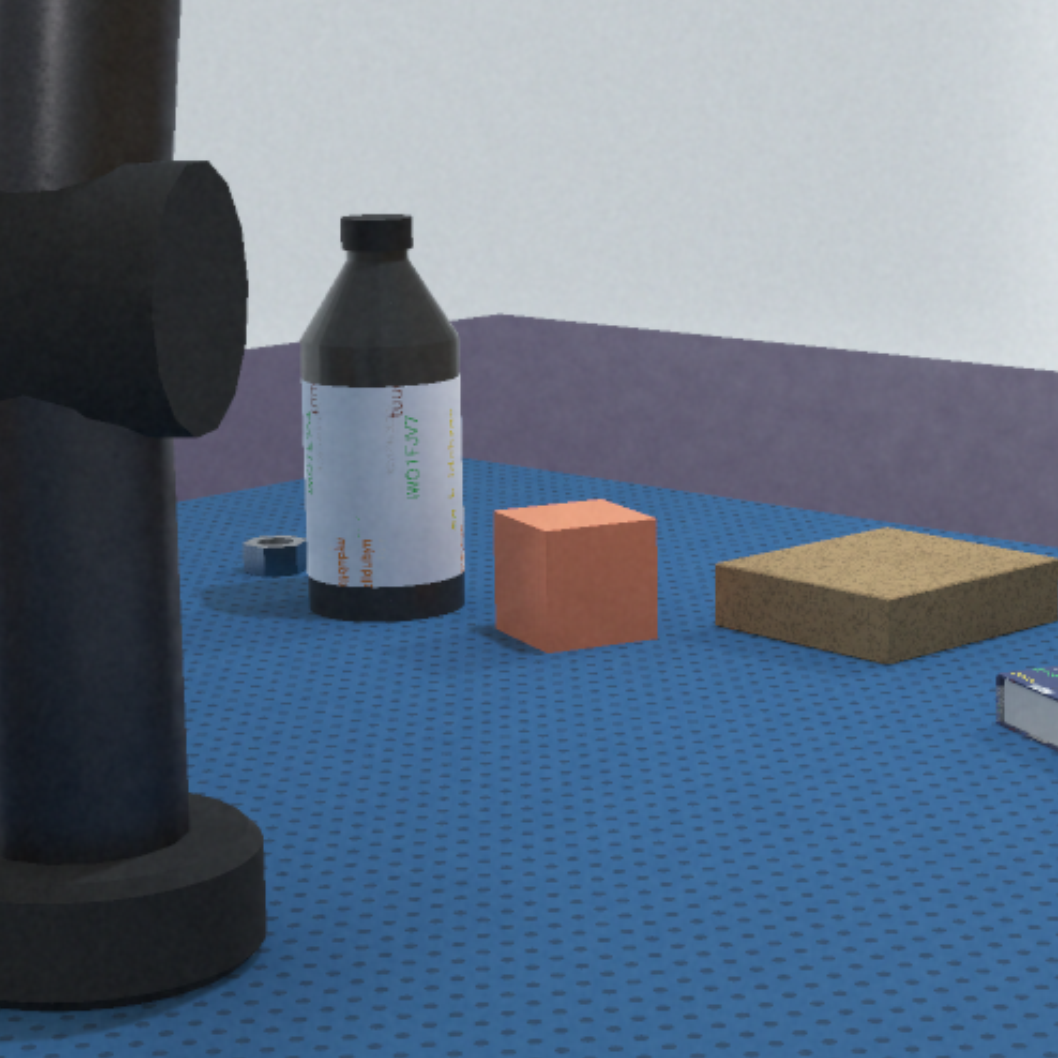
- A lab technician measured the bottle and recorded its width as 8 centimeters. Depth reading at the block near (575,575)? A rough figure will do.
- 140 centimeters.
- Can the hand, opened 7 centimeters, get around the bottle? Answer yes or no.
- No.
